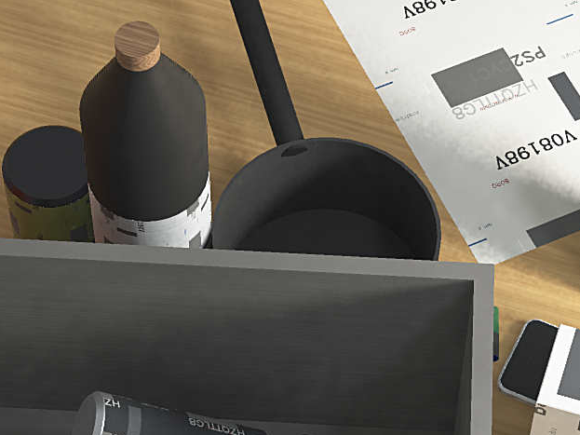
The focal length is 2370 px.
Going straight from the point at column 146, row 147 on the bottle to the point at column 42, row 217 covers 0.18 m.
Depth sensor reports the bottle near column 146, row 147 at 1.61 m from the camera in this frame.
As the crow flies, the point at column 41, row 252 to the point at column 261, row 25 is 0.33 m.
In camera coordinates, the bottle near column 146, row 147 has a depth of 1.61 m.
